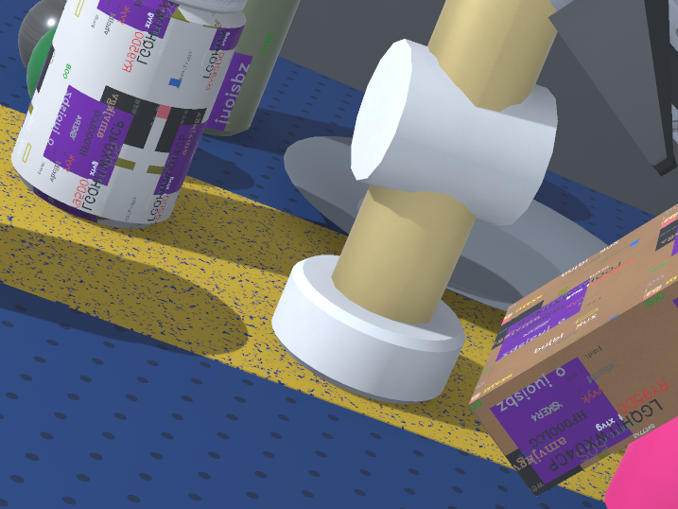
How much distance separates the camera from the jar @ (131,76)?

The distance between the lens and the jar @ (131,76) is 98cm.

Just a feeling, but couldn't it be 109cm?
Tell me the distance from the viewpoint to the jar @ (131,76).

In camera coordinates, the jar @ (131,76) has a depth of 98cm.

